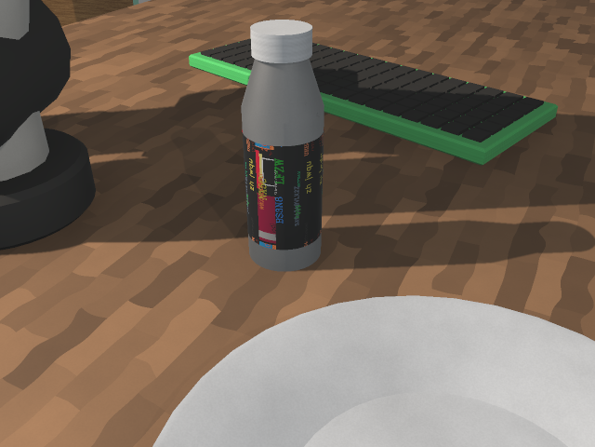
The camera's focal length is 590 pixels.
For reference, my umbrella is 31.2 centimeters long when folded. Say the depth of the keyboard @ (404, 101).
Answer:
51.6 centimeters
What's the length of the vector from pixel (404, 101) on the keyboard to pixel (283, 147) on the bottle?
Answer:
25.4 centimeters
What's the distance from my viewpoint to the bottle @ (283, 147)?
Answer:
29.3 centimeters
